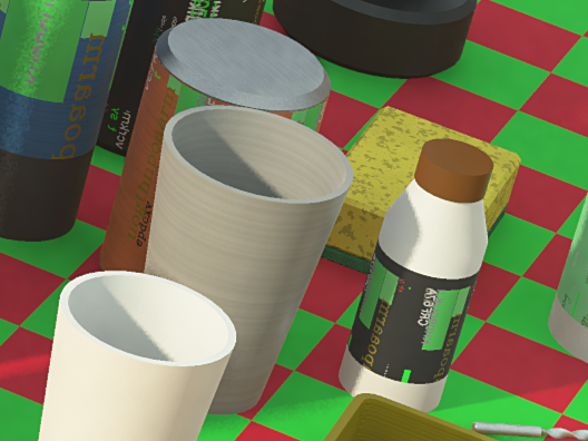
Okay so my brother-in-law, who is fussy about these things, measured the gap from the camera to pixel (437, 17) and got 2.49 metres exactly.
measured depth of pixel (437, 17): 2.49 metres.
